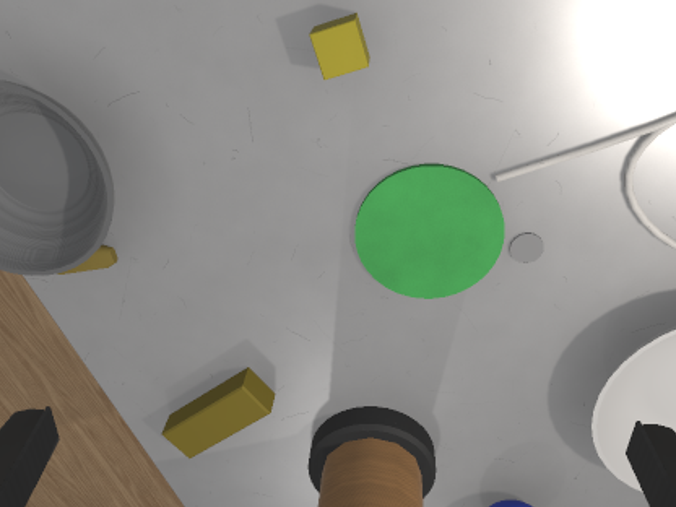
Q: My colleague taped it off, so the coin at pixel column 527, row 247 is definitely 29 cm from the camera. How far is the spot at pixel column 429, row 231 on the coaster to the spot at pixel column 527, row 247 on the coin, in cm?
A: 4.5 cm
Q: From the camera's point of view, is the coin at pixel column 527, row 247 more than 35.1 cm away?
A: No
